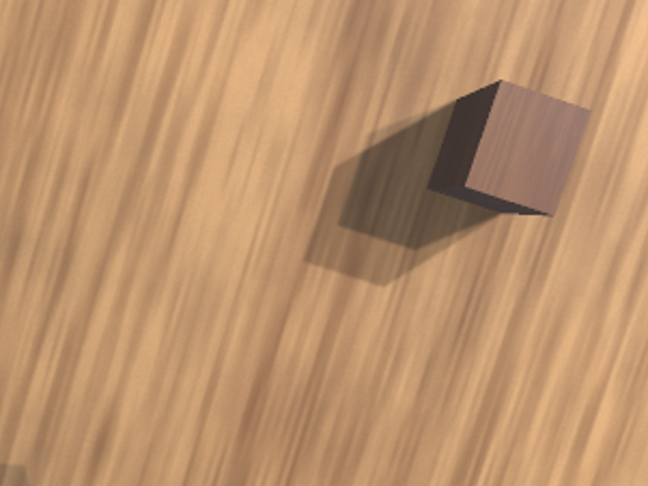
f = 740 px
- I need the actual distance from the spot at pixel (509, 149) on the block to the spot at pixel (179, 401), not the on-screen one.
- 0.14 meters.
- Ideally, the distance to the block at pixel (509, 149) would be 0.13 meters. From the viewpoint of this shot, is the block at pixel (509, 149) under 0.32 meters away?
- Yes.
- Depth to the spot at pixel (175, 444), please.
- 0.26 meters.
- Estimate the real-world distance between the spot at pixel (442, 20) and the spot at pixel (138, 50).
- 0.1 meters.
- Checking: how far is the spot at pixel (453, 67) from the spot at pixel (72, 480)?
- 0.2 meters.
